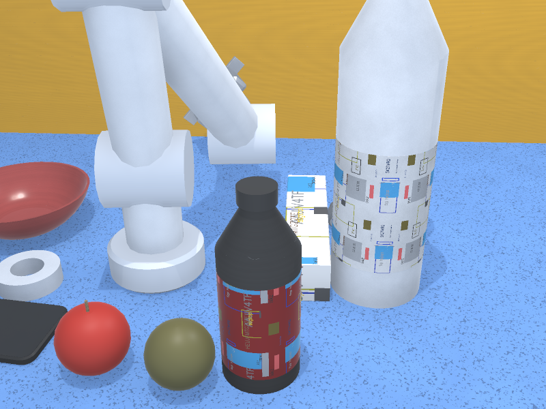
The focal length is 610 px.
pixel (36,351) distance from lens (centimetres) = 51.4
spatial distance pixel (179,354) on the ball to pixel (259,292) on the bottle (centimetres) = 7.9
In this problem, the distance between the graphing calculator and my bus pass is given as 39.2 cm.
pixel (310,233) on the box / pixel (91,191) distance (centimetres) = 33.1
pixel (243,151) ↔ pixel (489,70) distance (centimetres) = 52.8
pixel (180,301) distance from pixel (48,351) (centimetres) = 12.5
